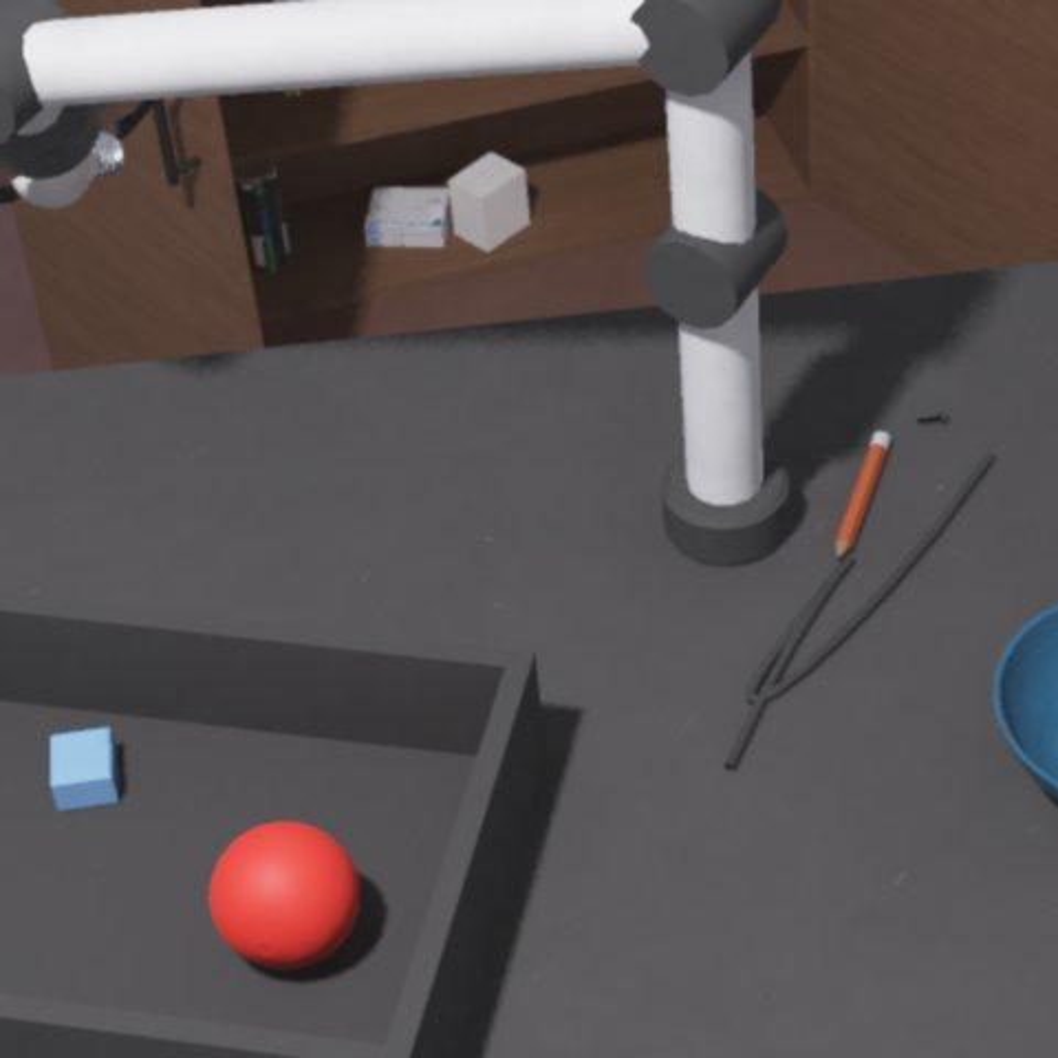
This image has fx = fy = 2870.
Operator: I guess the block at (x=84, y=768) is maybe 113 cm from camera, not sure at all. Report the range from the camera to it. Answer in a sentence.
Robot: The block at (x=84, y=768) is at a depth of 148 cm.
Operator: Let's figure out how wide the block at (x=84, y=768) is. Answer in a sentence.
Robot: In reality, the block at (x=84, y=768) is 3 cm wide.
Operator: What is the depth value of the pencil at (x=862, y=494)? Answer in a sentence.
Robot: Seen from the camera, the pencil at (x=862, y=494) lies at a depth of 163 cm.
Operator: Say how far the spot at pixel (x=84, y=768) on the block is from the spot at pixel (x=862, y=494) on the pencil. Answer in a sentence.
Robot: Going straight from the spot at pixel (x=84, y=768) on the block to the spot at pixel (x=862, y=494) on the pencil covers 46 cm.
